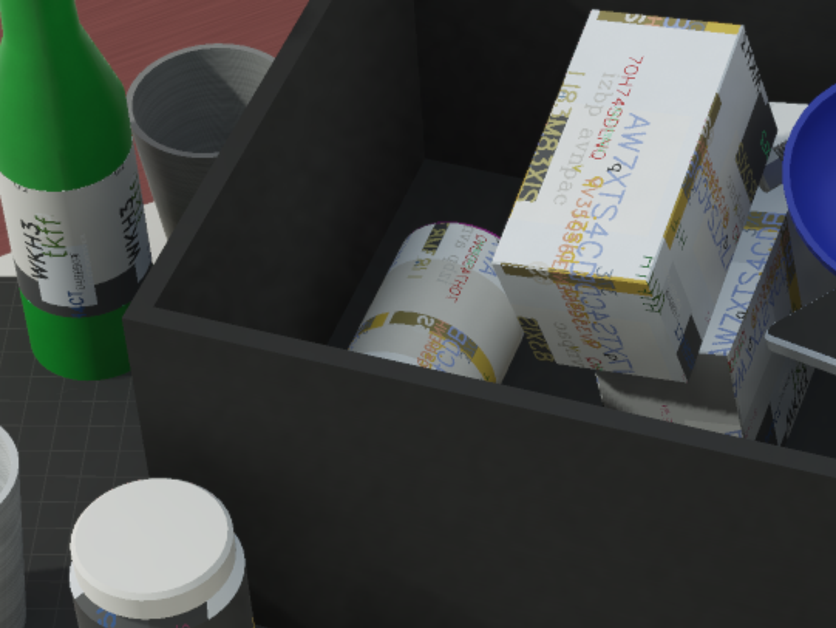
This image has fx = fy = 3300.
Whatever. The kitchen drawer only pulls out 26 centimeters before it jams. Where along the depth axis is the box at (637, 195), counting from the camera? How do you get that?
Real size ≈ 14.9 cm
Edges: (574, 366), (697, 21)
Size in pixels = √((697 − 574)² + (366 − 21)²) = 366 px
Distance from the camera = focal length × real size / size in pixels = 3300 × 14.9 / 366 = 134.3 cm
